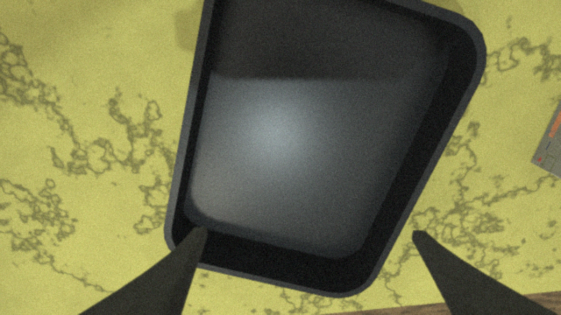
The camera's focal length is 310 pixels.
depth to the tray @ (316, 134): 0.208 meters
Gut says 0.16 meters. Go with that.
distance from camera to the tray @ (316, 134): 0.208 meters
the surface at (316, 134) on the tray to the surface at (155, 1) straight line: 0.124 meters
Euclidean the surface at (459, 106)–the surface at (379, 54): 0.054 meters
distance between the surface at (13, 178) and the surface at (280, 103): 0.199 meters
